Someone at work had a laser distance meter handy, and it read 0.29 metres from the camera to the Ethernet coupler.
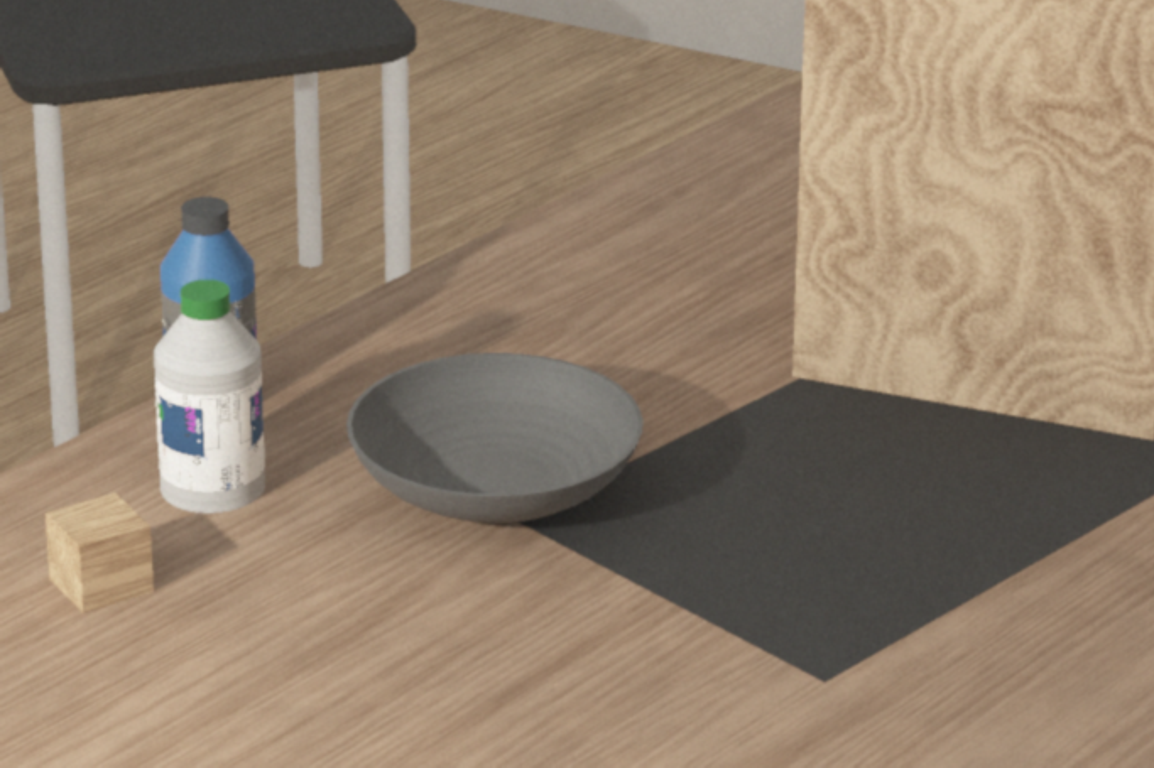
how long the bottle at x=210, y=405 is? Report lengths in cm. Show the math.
Depth ~ 244.8 cm
Edge pixels: (204, 279), (214, 511)
Apparent size = sqrt((214 - 204)**2 + (511 - 279)**2) = 232 px
Focal length ~ 4010 px
Actual size = depth * apparent size / focal length = 244.8 * 232 / 4010 = 14.2 cm
